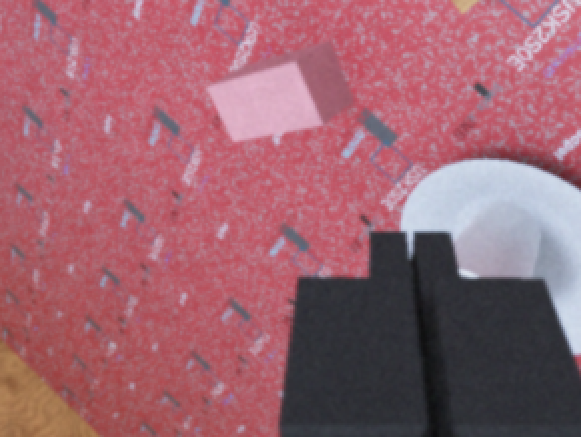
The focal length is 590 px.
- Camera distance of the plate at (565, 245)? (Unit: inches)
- 15 inches.
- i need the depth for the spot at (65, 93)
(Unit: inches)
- 25.4 inches.
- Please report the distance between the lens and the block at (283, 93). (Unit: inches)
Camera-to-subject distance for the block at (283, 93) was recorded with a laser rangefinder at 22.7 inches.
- 22.7 inches.
